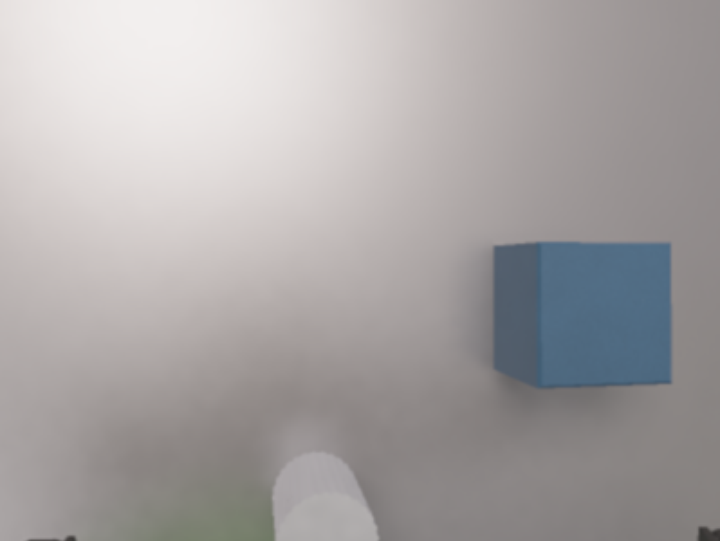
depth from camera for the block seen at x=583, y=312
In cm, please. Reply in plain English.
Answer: 14.3 cm.
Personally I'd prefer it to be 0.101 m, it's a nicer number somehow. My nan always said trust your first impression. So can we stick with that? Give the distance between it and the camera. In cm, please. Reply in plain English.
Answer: I'd estimate 14.3 cm.
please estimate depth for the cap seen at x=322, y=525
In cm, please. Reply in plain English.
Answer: 13.5 cm from the camera.
